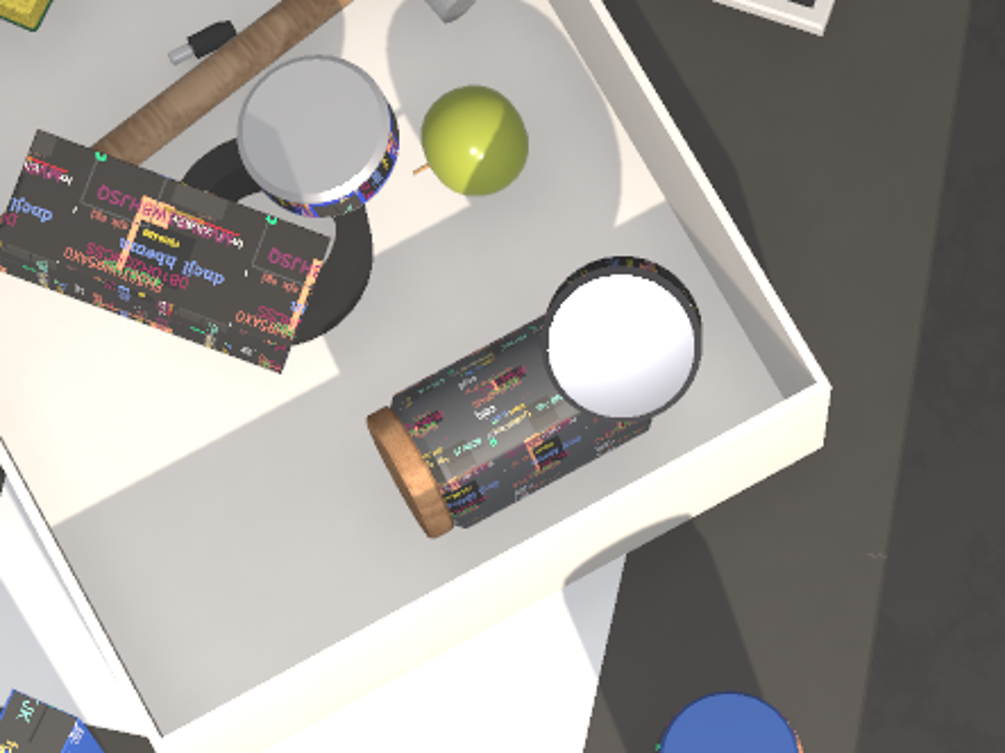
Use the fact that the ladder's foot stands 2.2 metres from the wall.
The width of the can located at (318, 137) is 0.09 metres.
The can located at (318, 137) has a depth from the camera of 2.19 metres.
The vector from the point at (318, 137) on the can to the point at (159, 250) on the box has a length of 0.13 metres.
